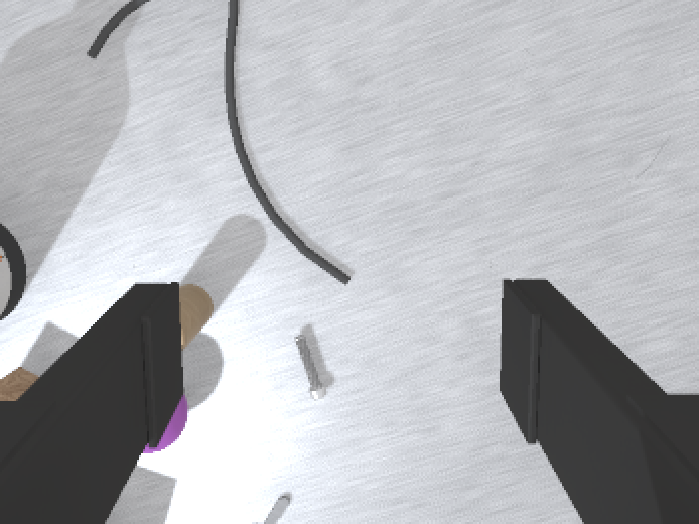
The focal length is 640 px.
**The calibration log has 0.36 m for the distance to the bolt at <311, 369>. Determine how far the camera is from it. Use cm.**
36cm

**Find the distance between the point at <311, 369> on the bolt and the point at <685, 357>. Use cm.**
19.7cm

